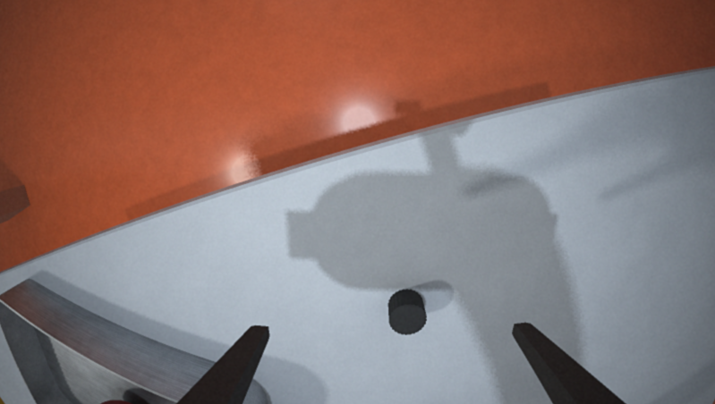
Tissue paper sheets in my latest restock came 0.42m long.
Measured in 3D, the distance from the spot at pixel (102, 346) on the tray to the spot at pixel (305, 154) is 0.97m.
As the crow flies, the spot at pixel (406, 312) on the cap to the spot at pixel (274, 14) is 1.13m.
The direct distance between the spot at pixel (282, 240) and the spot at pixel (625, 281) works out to 0.23m.
